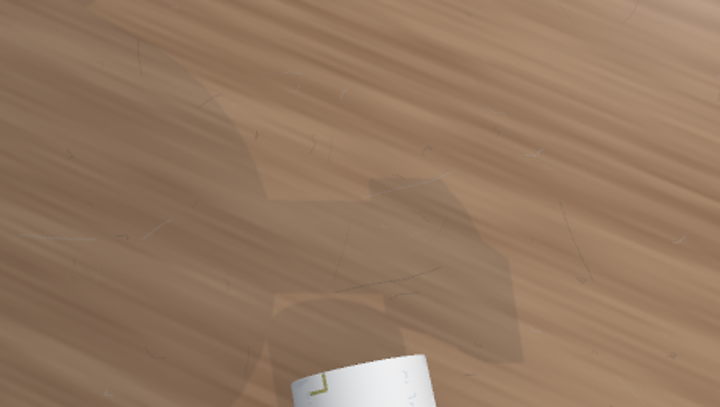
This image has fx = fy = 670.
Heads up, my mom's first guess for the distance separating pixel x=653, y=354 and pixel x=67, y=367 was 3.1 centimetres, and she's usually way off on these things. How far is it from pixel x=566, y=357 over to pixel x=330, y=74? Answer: 10.6 centimetres
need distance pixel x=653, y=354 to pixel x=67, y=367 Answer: 15.7 centimetres
